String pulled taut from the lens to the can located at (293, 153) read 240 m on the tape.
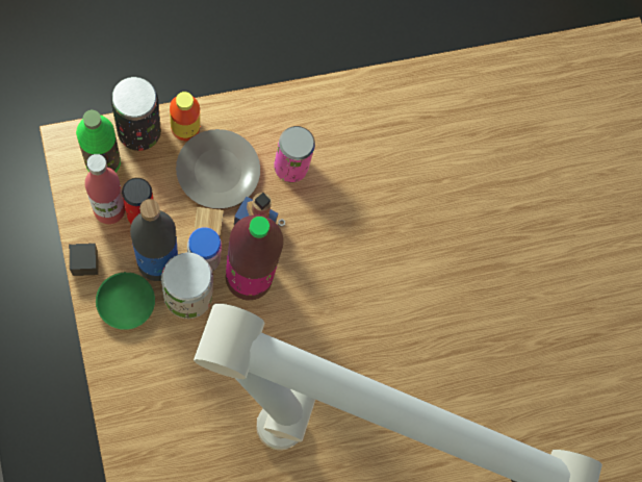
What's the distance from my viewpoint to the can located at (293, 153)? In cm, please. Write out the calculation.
240 m can't be right, so I'll go by the picture.
Physical size ≈ 6.3 cm
Edges: (276, 150), (311, 158)
Size in pixels = √((311 - 276)² + (158 - 150)²) = 36 px
Focal length ≈ 950 px
Depth = focal length · physical size / size in pixels = 950 · 6.3 / 36 = 166.2 cm
